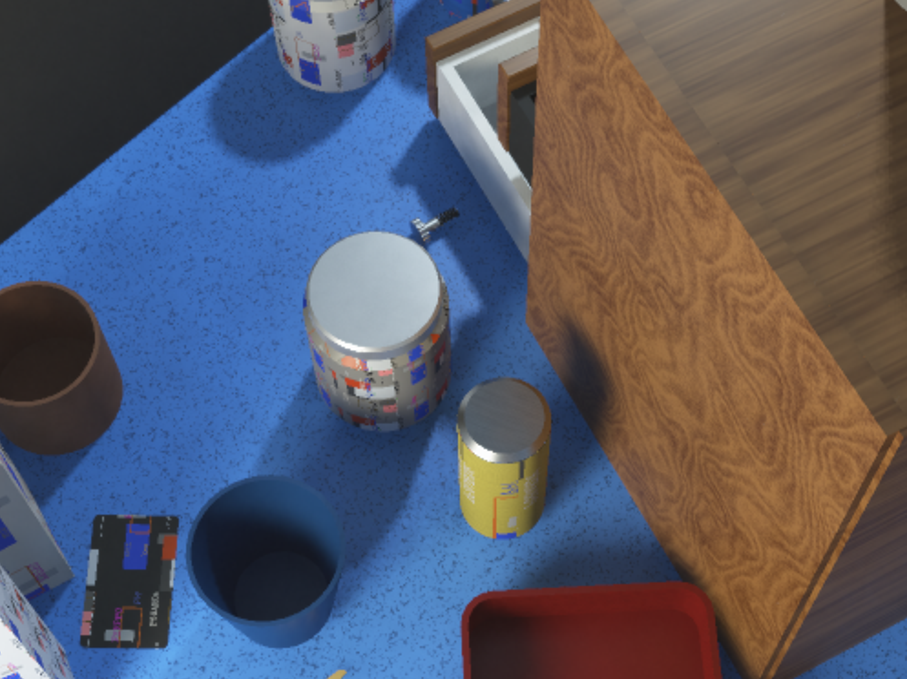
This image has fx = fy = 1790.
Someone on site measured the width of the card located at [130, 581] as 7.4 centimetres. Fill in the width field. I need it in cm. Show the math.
Physical span ≈ 7.4 cm (given)
There's nothing to calculate: the width is 7.4 cm.
